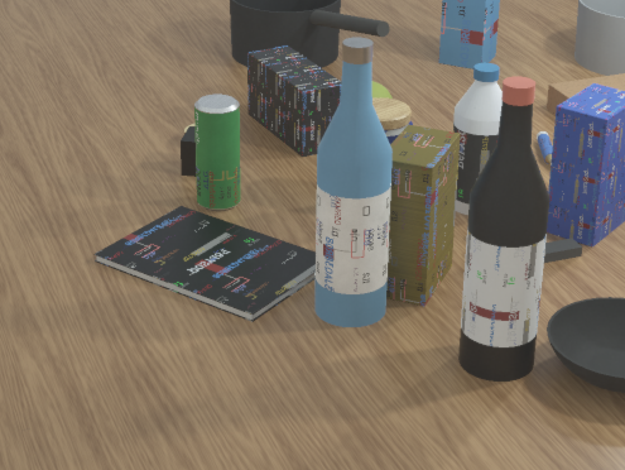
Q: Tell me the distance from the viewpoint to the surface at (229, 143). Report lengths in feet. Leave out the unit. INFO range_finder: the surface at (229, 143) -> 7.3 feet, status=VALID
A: 7.3
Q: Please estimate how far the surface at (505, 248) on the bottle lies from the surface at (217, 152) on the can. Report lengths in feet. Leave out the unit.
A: 2
